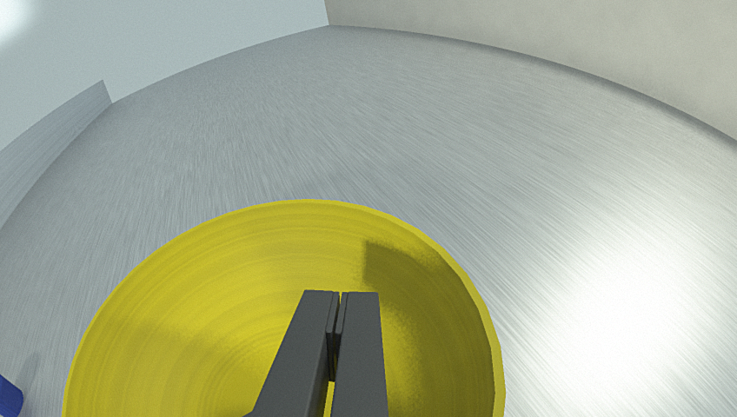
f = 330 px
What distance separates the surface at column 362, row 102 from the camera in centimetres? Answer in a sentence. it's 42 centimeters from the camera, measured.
In camera coordinates, the surface at column 362, row 102 has a depth of 42 centimeters.
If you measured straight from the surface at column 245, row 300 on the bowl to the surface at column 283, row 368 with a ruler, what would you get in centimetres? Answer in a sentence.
The 3D distance between the surface at column 245, row 300 on the bowl and the surface at column 283, row 368 comes to 11 centimeters.
